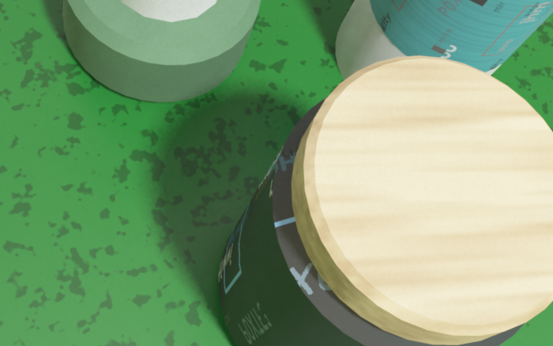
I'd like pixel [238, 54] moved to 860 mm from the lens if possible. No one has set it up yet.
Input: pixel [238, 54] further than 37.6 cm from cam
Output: No
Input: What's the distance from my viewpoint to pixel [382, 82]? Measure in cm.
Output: 18.8 cm
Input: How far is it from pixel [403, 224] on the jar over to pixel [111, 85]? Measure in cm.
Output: 14.2 cm
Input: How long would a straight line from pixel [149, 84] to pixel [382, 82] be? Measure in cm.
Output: 10.9 cm
